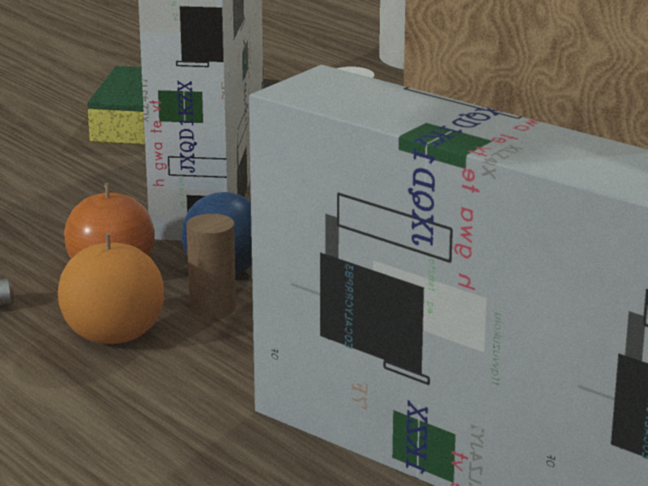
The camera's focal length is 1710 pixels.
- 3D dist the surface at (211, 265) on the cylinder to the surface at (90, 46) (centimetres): 57
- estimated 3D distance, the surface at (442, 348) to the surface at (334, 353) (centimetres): 8
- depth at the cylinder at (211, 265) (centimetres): 108
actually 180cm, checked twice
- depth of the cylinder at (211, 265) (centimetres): 180
